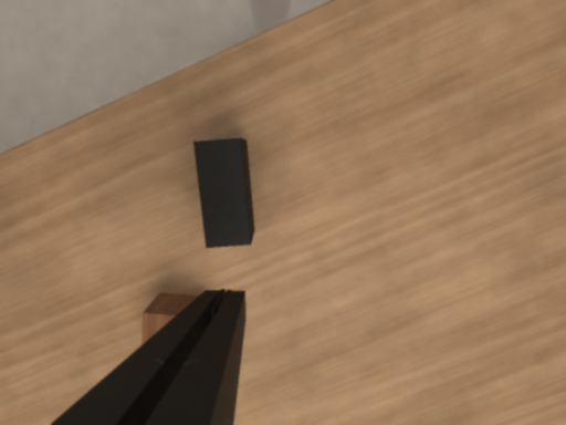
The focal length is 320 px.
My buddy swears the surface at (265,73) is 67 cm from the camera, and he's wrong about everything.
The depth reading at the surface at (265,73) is 21 cm.
